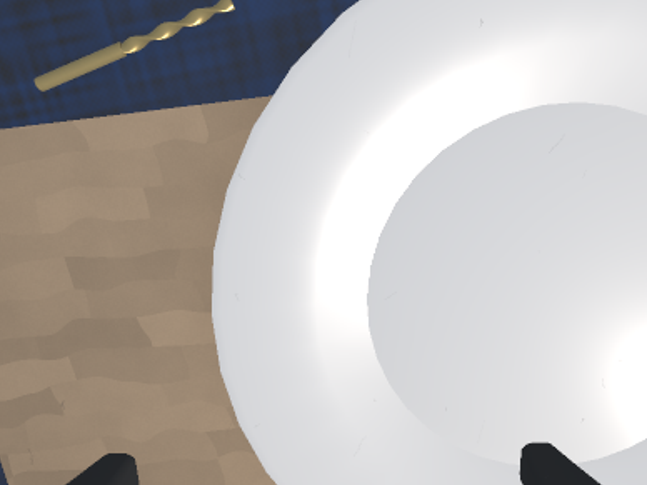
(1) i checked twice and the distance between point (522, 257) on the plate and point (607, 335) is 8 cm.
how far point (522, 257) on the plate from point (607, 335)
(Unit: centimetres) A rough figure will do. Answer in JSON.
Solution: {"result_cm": 8}
